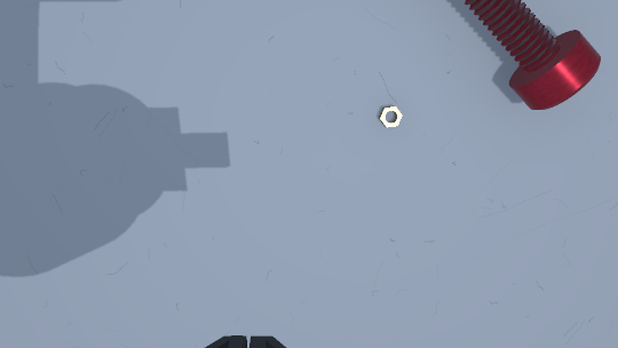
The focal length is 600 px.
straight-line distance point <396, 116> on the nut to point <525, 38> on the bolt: 68 mm
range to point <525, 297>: 325 mm
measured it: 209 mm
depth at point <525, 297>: 209 mm
